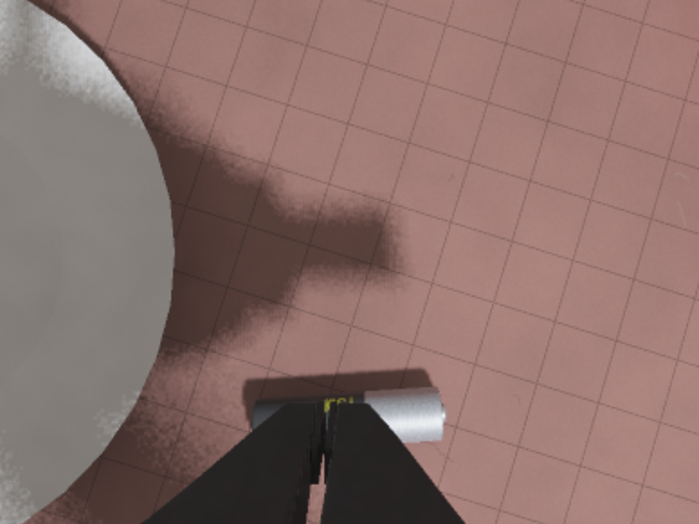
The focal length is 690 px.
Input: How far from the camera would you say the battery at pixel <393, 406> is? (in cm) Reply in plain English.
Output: The camera sees the battery at pixel <393, 406> at a depth of 18.2 centimeters.
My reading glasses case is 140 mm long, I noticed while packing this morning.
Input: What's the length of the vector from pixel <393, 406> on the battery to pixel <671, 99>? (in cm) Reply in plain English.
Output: In the real scene, pixel <393, 406> on the battery and pixel <671, 99> are separated by 12 centimeters, point to point.
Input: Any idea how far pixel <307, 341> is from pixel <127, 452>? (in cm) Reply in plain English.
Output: Measured point to point, pixel <307, 341> and pixel <127, 452> are 5.9 centimeters apart.
